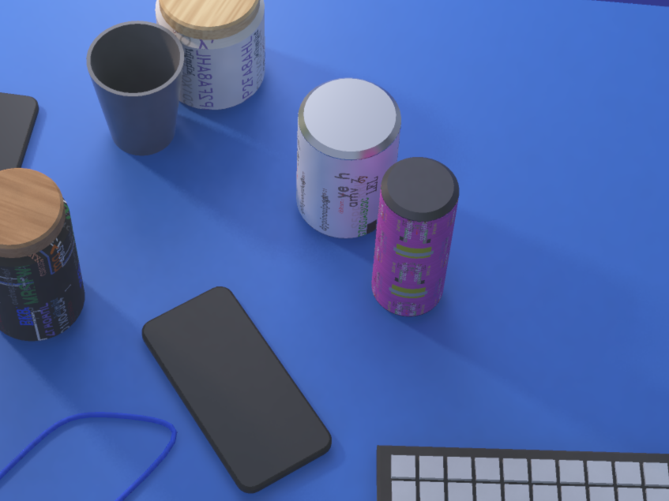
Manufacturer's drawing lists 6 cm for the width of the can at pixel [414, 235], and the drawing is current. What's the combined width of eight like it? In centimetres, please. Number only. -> 48
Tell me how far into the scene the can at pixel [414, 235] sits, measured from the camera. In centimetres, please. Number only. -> 124
